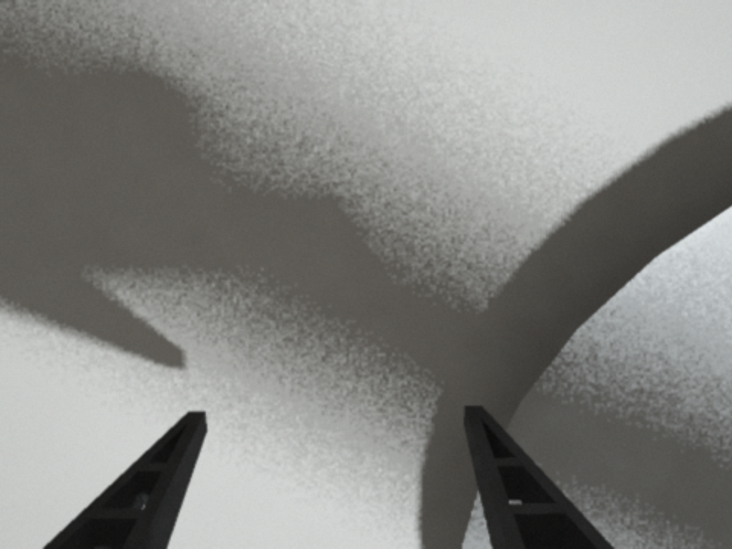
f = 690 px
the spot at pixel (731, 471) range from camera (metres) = 0.188
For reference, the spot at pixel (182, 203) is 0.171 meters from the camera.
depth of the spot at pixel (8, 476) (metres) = 0.205
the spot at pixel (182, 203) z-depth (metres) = 0.171
